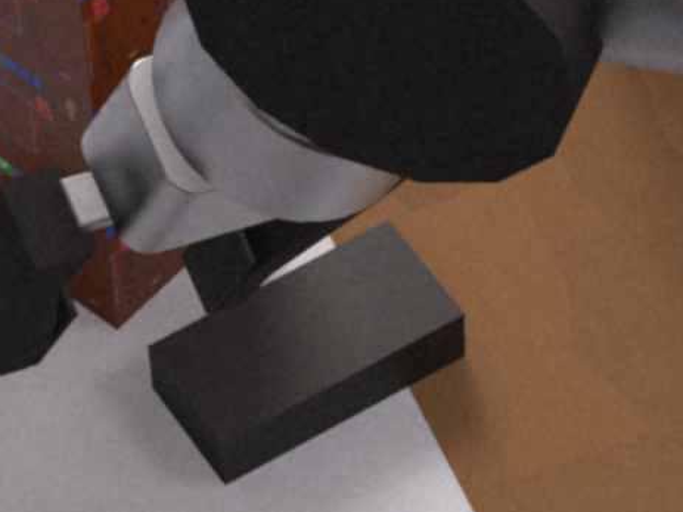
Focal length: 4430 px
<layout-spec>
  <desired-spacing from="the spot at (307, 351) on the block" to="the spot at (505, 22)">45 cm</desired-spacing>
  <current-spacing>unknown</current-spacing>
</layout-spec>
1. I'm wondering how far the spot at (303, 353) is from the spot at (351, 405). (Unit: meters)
approximately 0.023 m
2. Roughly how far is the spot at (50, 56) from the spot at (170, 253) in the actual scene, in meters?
approximately 0.113 m
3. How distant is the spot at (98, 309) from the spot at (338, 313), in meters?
approximately 0.078 m
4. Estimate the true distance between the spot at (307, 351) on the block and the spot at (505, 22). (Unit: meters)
approximately 0.428 m
